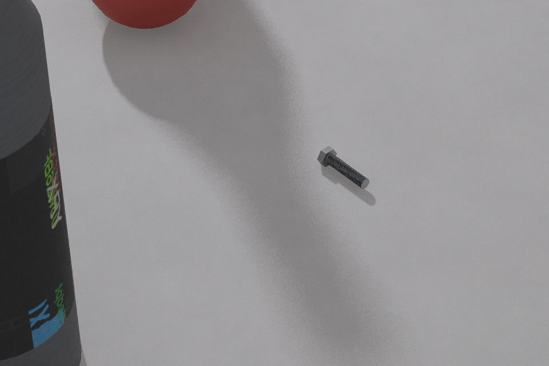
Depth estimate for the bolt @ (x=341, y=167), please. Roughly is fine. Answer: 83cm
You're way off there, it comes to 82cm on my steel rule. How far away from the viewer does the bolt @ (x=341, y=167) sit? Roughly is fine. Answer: 82cm
